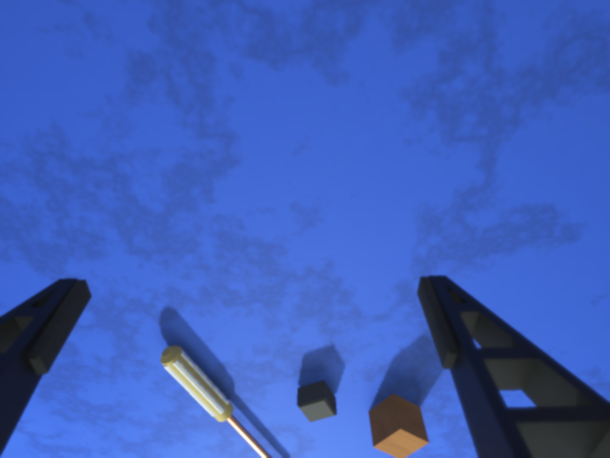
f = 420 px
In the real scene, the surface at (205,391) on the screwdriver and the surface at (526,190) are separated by 20.3 centimeters, point to point.
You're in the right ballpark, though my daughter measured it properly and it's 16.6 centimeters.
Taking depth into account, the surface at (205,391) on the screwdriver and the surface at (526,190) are 16.6 centimeters apart.
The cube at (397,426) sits 20.5 centimeters from the camera.
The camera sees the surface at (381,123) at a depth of 14.1 centimeters.
